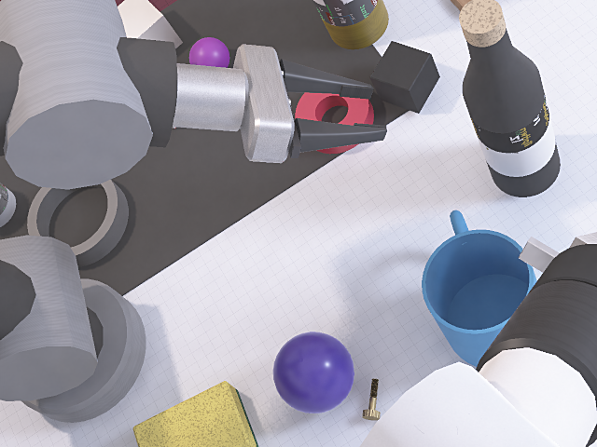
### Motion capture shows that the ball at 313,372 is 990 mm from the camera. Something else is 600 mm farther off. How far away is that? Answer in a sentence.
It works out to 1590 mm.

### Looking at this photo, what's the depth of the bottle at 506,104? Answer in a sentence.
The depth is 932 mm.

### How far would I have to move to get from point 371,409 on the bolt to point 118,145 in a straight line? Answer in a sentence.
I get 353 mm.

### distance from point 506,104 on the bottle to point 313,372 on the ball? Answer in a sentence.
I get 285 mm.

